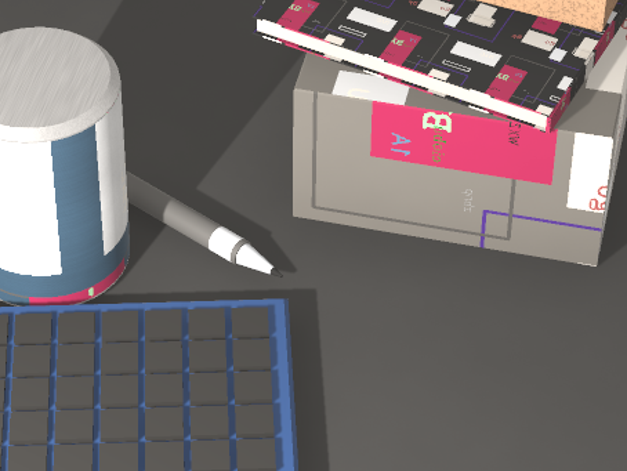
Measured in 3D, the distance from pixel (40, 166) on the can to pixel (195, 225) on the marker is 4.4 inches.
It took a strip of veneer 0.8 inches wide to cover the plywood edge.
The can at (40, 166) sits 40.4 inches from the camera.
